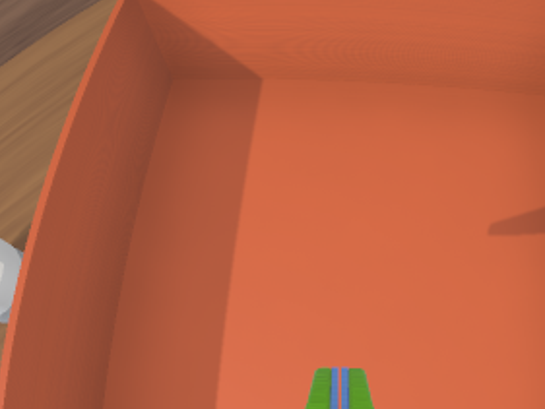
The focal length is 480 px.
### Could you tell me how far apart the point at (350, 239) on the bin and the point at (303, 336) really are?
Approx. 5.2cm

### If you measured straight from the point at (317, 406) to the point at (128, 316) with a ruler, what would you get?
Approx. 15.2cm

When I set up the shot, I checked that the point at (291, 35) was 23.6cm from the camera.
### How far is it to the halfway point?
11.8cm

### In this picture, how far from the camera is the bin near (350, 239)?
Approx. 22.6cm

